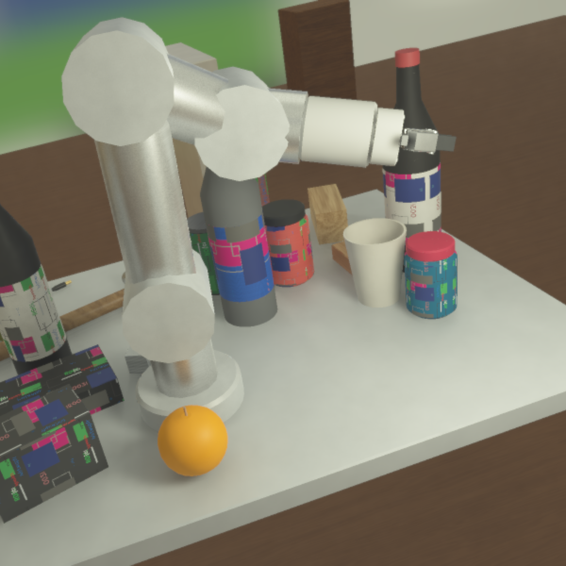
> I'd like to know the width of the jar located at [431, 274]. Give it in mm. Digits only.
61
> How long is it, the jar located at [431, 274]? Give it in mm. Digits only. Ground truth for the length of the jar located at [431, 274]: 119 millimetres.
119
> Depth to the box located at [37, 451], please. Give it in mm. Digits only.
701
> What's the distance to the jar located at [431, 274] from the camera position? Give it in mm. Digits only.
862
